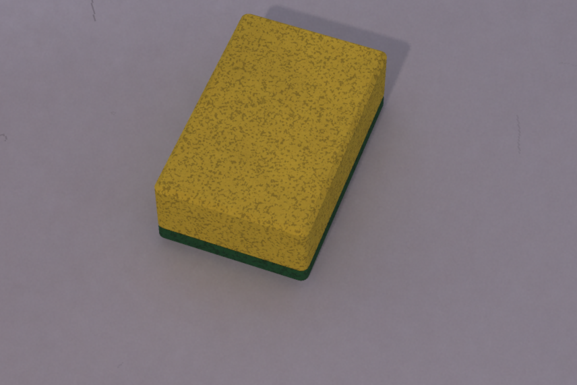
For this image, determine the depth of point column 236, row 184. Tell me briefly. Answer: 664 mm, roughly.
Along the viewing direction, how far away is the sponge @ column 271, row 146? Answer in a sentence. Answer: The depth is 674 mm.
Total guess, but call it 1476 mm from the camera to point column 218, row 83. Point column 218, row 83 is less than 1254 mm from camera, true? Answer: Yes
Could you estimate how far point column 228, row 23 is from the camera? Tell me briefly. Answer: 755 mm.
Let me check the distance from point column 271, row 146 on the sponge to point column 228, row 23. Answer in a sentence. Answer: The distance is about 100 mm.
